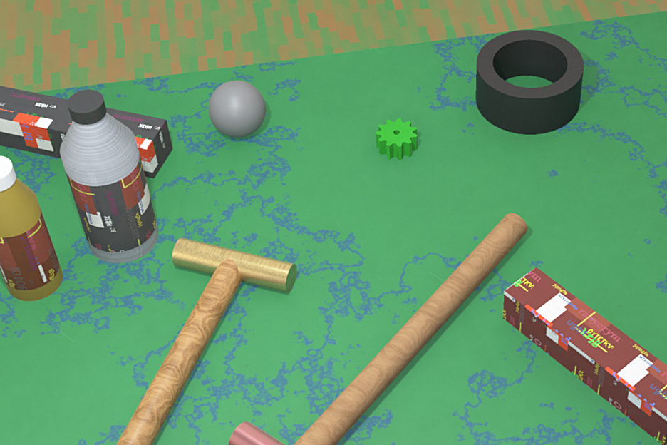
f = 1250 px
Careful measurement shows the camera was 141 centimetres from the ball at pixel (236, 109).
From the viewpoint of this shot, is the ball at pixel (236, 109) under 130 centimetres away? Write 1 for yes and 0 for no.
0

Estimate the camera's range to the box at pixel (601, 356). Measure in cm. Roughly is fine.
119

